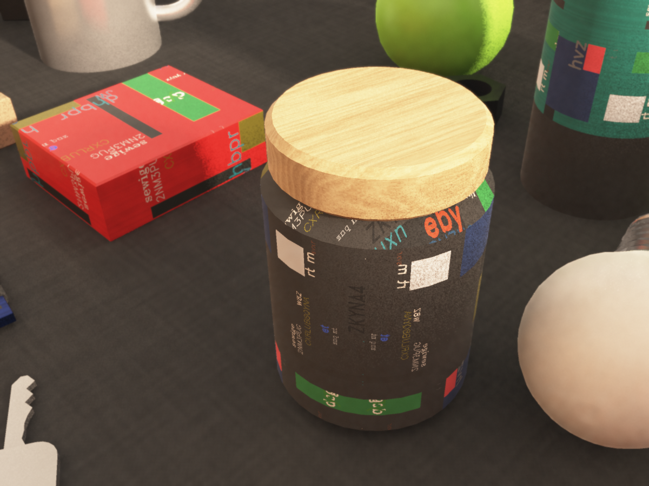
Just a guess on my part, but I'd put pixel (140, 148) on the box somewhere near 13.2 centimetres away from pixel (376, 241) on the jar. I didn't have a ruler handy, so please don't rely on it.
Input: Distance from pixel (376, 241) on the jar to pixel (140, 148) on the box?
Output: Close to 16.5 centimetres.
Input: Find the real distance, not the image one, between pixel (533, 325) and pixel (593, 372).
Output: The distance is about 2.2 centimetres.
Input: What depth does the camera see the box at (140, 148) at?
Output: About 29.6 centimetres.
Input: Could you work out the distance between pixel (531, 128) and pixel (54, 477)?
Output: That's roughly 23.1 centimetres.
